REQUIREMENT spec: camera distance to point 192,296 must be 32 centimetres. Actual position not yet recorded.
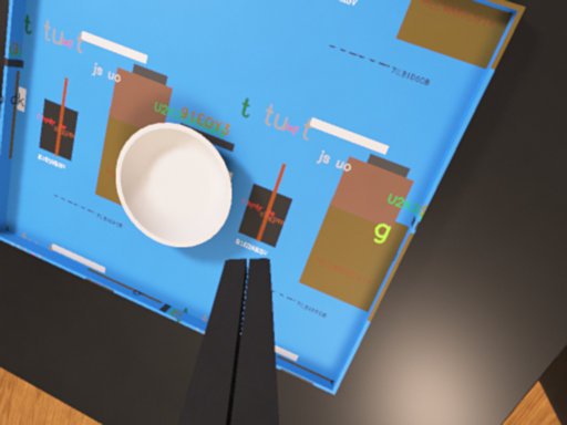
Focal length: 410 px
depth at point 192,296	28.4 centimetres
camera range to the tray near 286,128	23.6 centimetres
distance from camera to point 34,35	25.8 centimetres
